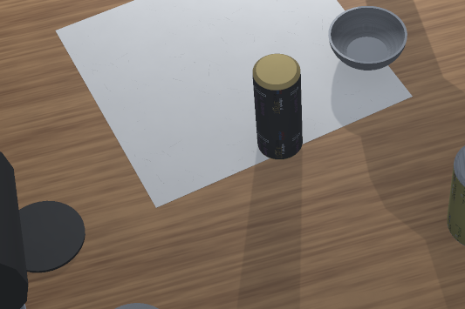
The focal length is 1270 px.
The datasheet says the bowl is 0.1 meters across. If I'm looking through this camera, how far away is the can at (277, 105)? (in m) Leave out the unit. 1.5
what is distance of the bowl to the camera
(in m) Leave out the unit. 1.7
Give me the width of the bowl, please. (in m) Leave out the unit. 0.1
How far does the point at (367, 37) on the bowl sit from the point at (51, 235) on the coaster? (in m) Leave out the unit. 0.5
